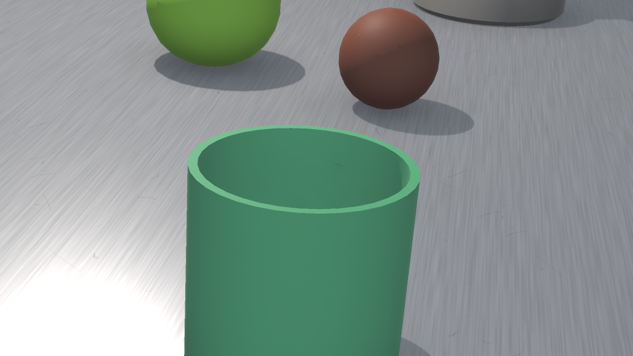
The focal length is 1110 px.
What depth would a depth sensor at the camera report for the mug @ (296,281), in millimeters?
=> Estimated at 320 mm.
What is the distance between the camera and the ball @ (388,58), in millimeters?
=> It's about 601 mm away.
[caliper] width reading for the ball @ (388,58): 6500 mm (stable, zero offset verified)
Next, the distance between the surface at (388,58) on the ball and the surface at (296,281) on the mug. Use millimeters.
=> I get 310 mm.
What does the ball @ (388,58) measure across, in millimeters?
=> It looks closer to 55 mm, so I'd double-check that 6500 mm.
